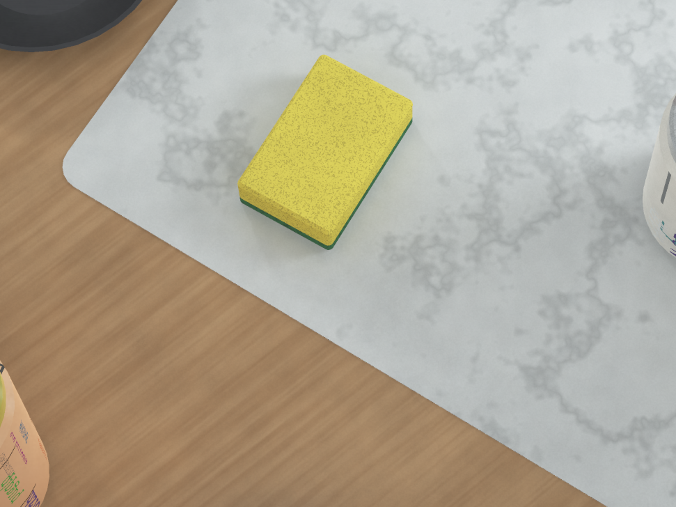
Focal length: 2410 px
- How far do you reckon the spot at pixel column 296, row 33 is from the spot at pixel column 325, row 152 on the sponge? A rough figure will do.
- 9 centimetres.
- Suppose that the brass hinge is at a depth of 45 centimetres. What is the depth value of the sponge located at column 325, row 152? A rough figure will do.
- 132 centimetres.
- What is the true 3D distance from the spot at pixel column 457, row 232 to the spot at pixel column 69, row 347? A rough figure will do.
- 22 centimetres.
